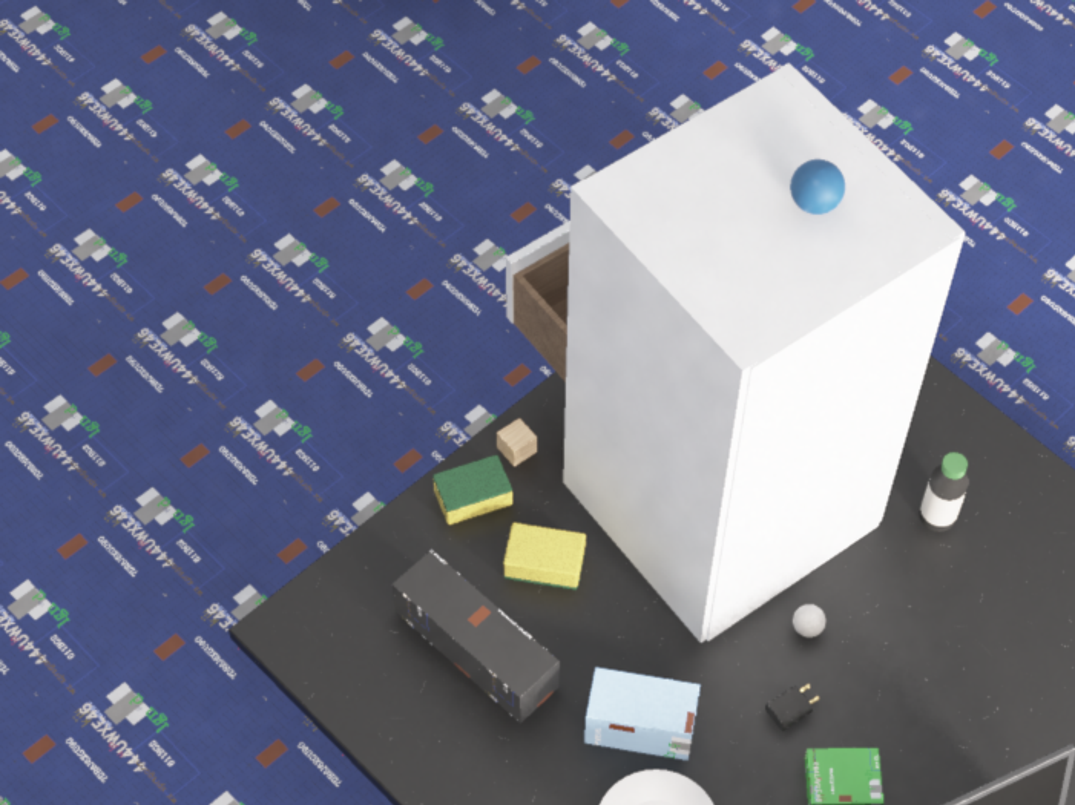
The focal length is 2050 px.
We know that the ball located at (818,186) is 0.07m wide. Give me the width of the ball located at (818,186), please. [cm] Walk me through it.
Physical size = 7.0 cm, as given
There's nothing to calculate: the width is 7.0 cm.
